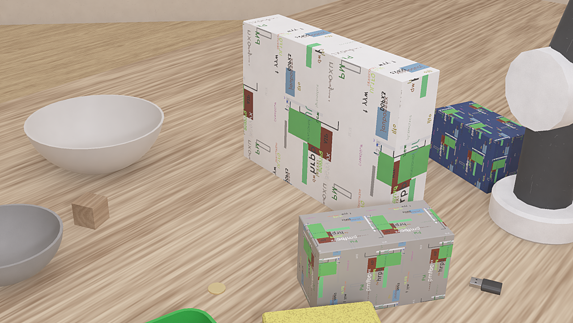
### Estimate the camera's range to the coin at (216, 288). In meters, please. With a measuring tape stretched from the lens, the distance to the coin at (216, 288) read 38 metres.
I think there's been a mix-up: it looks like 0.7 metres, not 38 metres.

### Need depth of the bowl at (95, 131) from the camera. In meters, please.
roughly 0.99 metres

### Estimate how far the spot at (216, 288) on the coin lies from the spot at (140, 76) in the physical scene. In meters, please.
roughly 0.65 metres

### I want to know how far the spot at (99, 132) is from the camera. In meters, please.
roughly 0.99 metres

